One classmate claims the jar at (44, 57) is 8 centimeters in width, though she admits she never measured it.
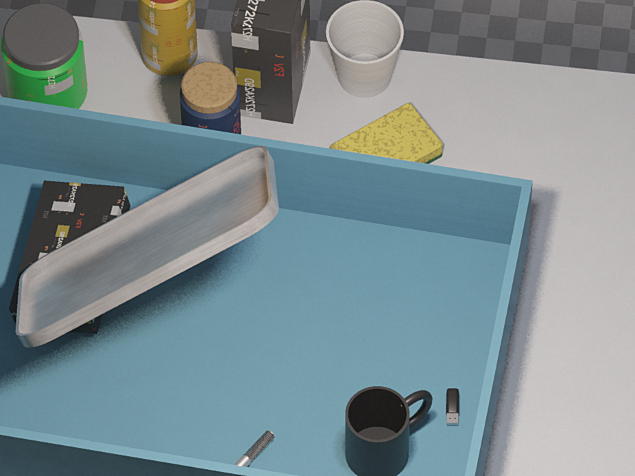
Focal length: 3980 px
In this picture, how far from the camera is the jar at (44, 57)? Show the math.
Real size ~ 8.8 cm
Endpoints: (3, 61), (84, 53)
Size in pixels = sqrt((84 - 3)**2 + (61 - 53)**2) = 81 px
Depth = focal length * real size / size in pixels = 3980 * 8.8 / 81 = 432.4 cm
